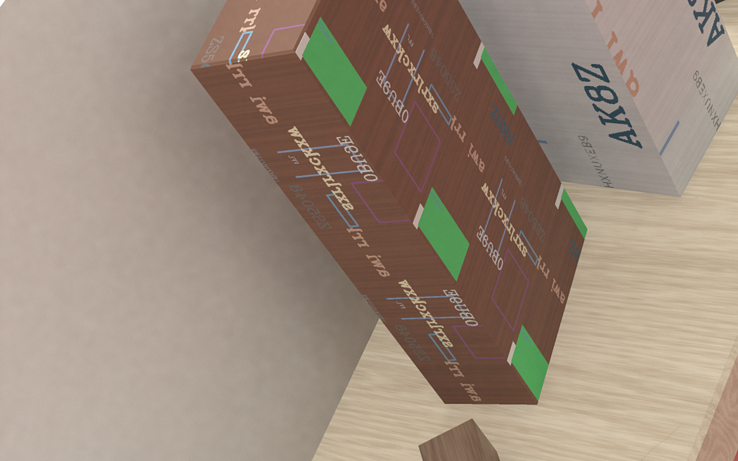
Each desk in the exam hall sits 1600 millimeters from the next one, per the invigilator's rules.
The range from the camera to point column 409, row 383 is 550 millimeters.
